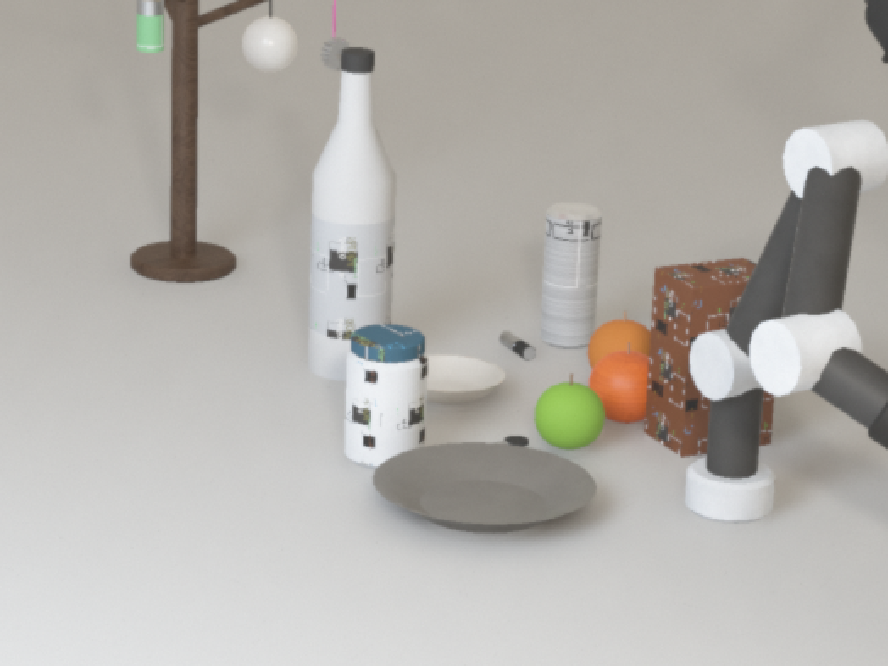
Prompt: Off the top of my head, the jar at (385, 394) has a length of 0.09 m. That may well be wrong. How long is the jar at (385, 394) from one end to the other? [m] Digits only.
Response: 0.12

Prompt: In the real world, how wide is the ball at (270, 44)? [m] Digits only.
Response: 0.05

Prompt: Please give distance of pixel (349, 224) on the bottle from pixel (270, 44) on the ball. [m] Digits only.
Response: 0.4

